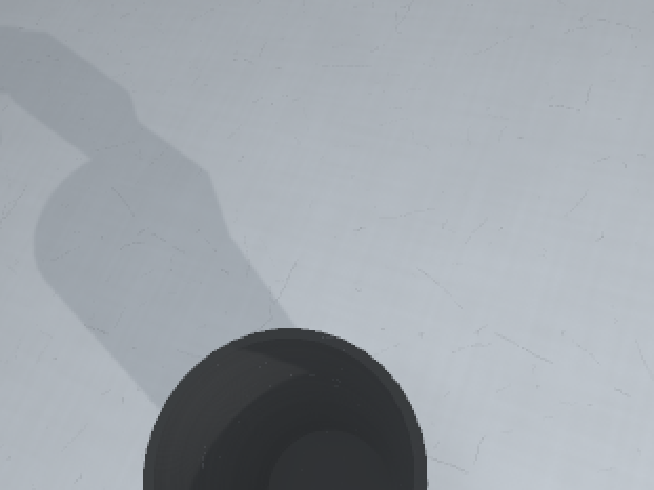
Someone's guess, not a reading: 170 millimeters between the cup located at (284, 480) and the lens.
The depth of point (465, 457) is 206 millimeters.
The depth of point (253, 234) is 268 millimeters.
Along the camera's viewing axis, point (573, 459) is 200 millimeters out.
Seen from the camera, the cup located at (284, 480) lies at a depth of 209 millimeters.
